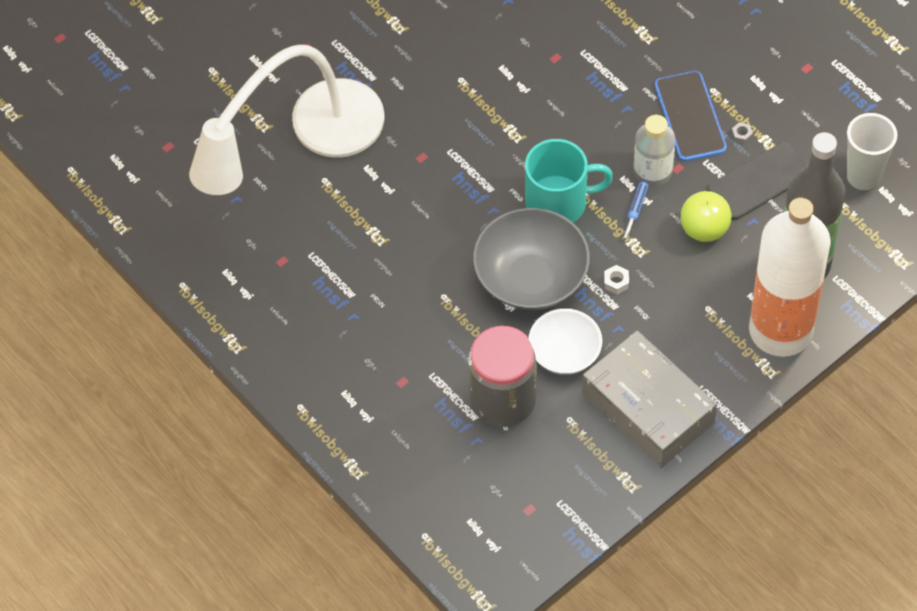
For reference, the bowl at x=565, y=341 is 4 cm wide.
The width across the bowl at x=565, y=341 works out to 4 cm.
